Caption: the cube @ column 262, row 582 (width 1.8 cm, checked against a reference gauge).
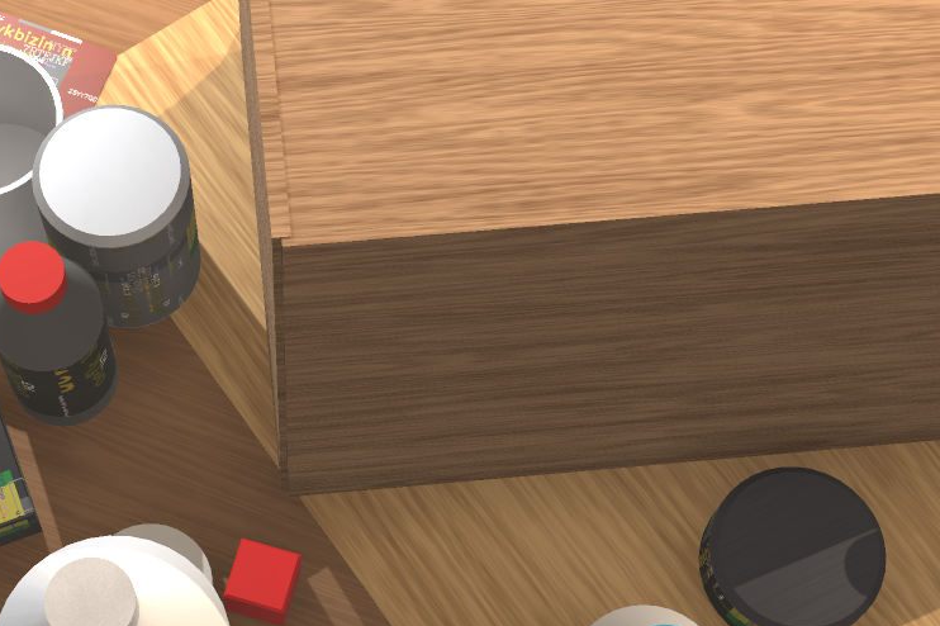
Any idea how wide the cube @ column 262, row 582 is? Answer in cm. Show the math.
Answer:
True size ≈ 1.8 cm, as given
Answer: 1.8 cm
